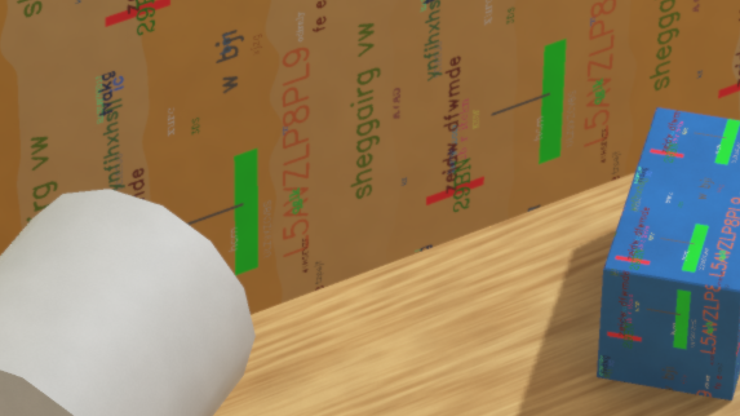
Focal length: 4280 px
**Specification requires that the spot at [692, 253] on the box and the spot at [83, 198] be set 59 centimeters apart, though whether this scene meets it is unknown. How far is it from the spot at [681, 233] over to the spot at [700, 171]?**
The direct distance between the spot at [681, 233] and the spot at [700, 171] works out to 5 centimeters.

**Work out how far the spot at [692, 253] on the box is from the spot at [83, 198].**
Measured point to point, the spot at [692, 253] on the box and the spot at [83, 198] are 54 centimeters apart.

